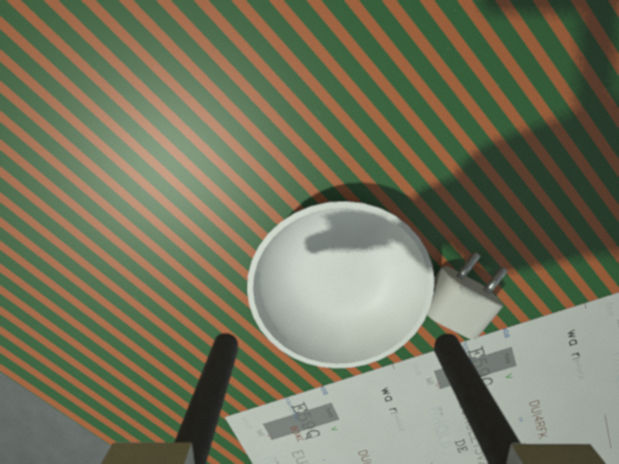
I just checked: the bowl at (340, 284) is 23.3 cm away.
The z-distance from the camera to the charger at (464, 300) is 21.2 cm.
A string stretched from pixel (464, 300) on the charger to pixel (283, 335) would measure 10.3 cm.
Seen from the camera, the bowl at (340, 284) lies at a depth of 23.3 cm.
